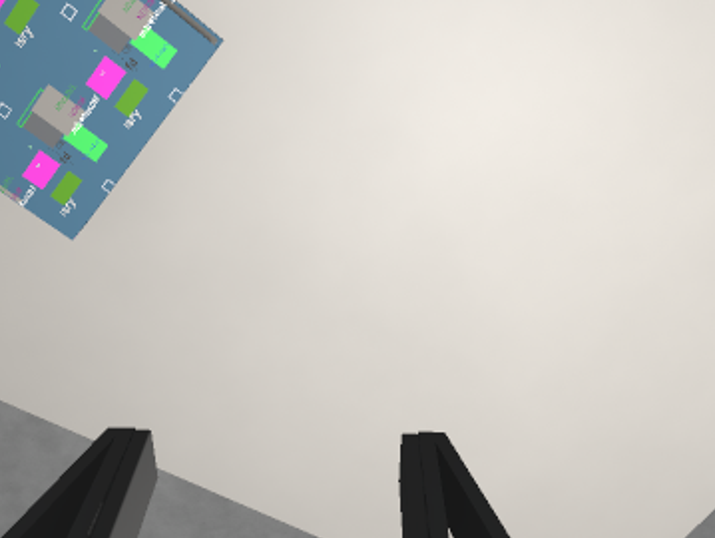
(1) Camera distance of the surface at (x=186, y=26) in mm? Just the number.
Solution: 327
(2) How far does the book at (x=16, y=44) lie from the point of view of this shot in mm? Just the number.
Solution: 328
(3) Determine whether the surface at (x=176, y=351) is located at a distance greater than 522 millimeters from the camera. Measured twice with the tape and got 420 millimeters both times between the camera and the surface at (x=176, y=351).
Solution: no
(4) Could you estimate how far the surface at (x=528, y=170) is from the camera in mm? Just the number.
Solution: 383
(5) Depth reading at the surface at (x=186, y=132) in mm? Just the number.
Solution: 370
